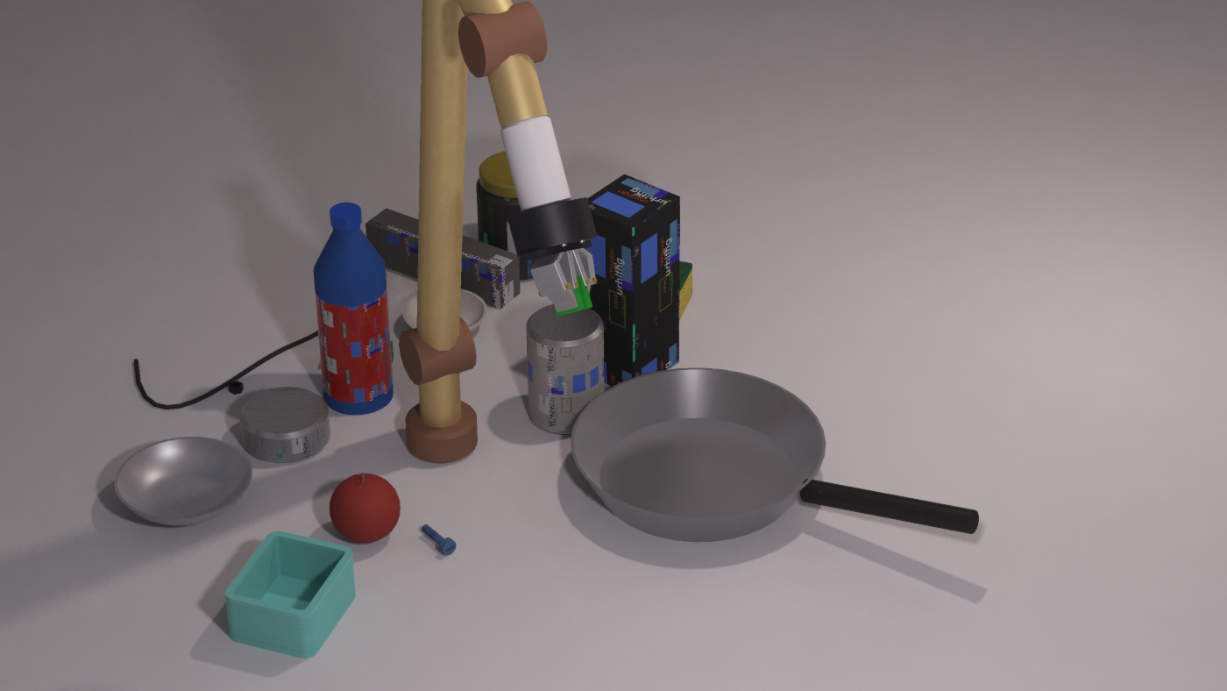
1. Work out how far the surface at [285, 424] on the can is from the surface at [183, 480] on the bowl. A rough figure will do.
11 centimetres
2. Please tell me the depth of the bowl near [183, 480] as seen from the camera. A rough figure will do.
268 centimetres
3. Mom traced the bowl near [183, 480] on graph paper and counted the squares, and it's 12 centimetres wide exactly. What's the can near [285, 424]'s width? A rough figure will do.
8 centimetres
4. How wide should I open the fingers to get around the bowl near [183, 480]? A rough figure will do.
12 centimetres
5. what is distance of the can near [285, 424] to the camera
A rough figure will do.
258 centimetres
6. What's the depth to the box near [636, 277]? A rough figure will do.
259 centimetres
